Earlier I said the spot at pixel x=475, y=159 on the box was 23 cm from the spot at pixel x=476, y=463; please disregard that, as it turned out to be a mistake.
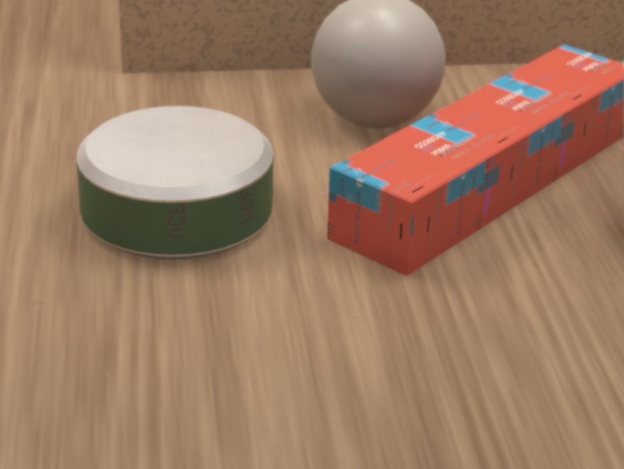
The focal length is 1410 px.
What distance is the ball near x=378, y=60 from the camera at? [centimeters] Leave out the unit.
66.5

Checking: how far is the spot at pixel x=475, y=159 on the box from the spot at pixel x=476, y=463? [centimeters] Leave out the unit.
16.2

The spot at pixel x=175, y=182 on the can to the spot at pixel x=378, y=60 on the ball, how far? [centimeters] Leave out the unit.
13.5

